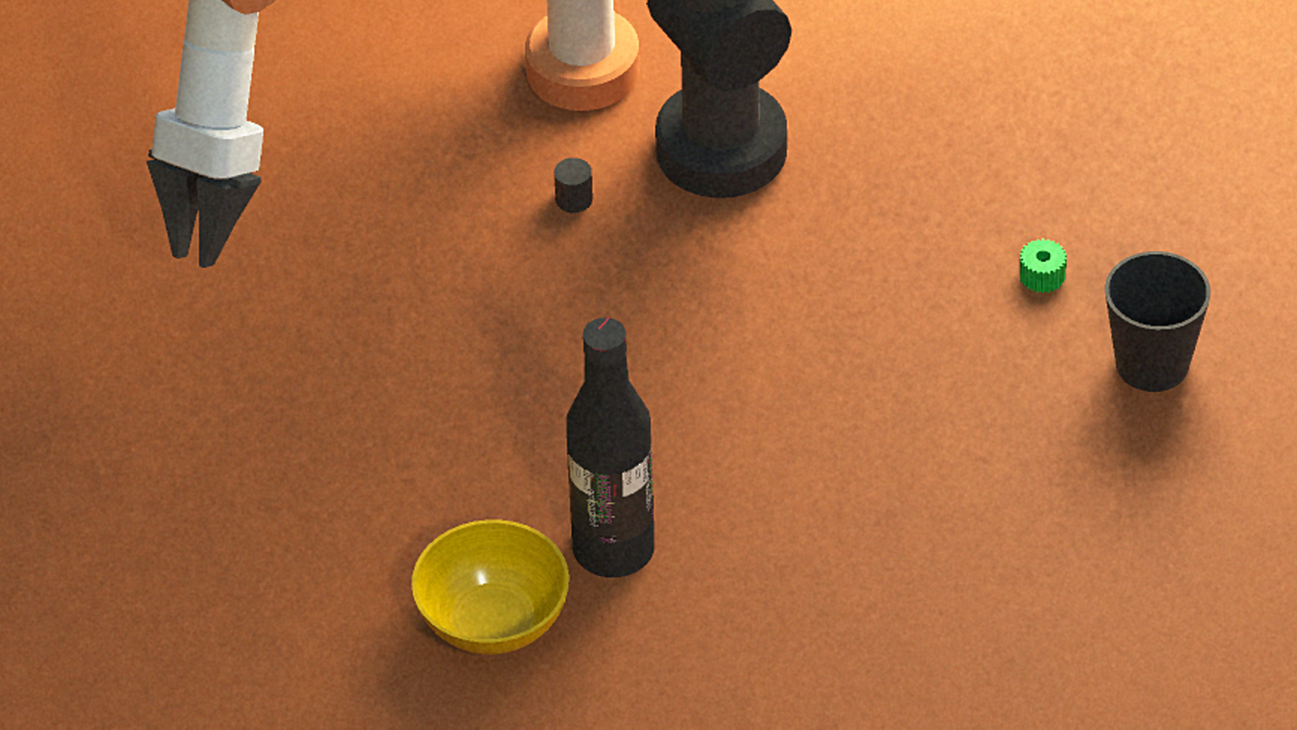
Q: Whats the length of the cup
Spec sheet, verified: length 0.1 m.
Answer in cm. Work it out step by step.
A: True size ≈ 10.0 cm (given)
There's nothing to calculate: the length is 10.0 cm.
